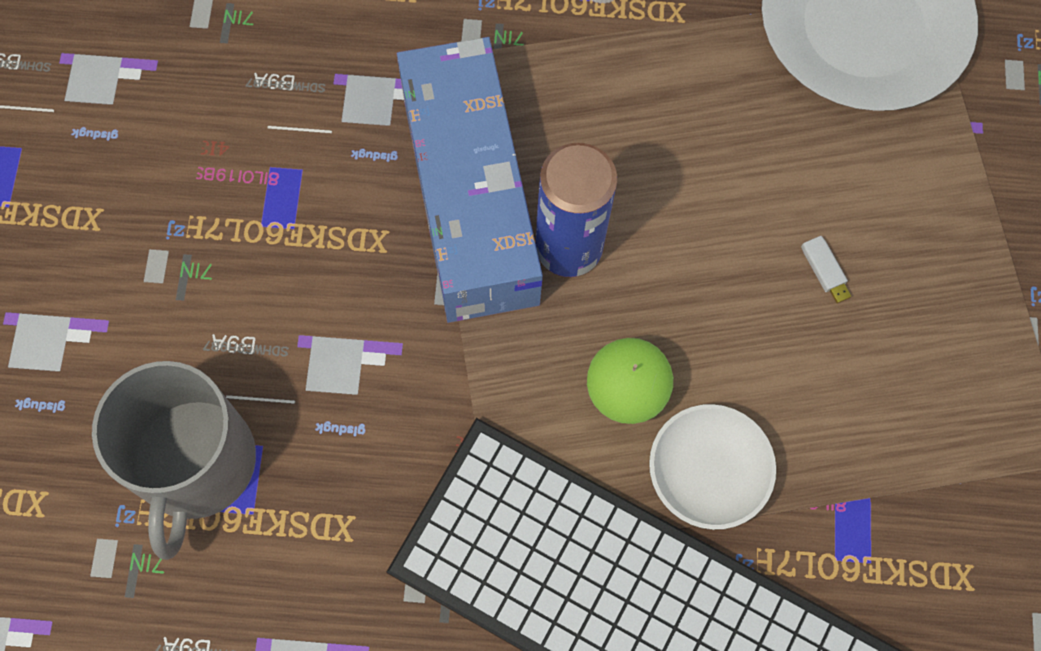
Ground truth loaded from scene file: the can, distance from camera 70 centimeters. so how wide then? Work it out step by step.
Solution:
Distance from the camera ≈ 70.0 cm, as given
Opposite edges: (538, 202), (609, 217)
Size in pixels = sqrt((609 - 538)^2 + (217 - 202)^2) = 73 px
Focal length ≈ 1260 px
Physical size = distance from the camera * size in pixels / focal length = 70.0 * 73 / 1260 = 4.1 cm
